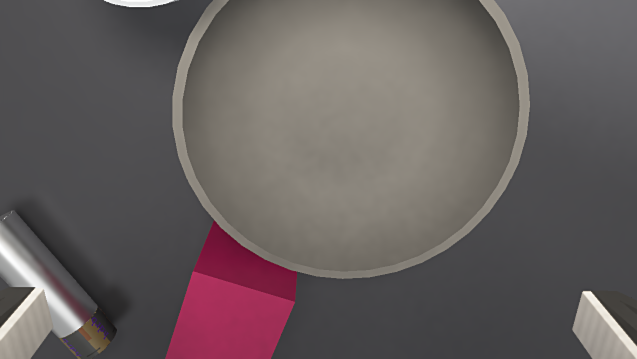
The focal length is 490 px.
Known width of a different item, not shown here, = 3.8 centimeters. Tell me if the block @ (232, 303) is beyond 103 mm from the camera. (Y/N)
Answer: Y
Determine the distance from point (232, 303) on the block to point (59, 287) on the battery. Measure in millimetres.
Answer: I get 82 mm.
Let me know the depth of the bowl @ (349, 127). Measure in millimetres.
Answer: 176 mm or so.
